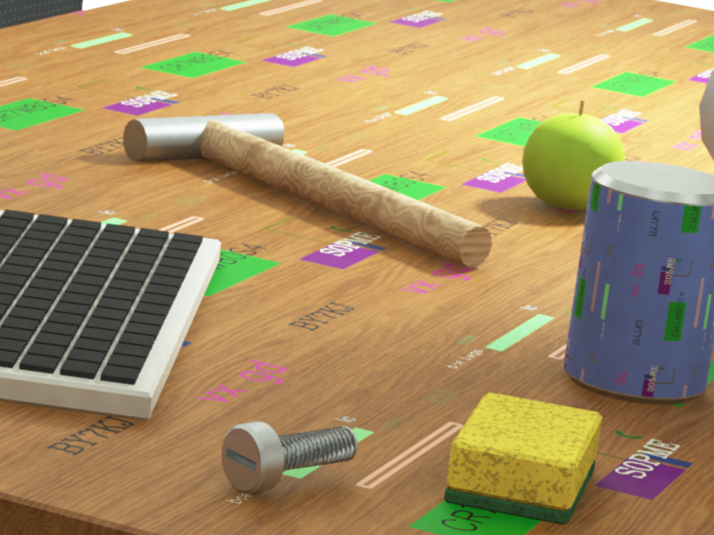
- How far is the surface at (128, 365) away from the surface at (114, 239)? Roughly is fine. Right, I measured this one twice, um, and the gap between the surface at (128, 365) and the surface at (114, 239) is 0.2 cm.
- 0.2 cm can't be right. It looks like about 0.2 metres.
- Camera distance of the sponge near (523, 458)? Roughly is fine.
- ~1.3 metres
